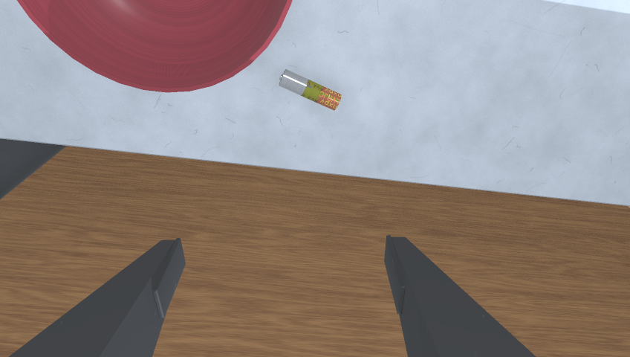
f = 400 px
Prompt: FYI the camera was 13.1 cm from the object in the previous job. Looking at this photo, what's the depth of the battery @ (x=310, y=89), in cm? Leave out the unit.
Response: 31.8

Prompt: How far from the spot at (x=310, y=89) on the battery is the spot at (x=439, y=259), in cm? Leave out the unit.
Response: 56.5

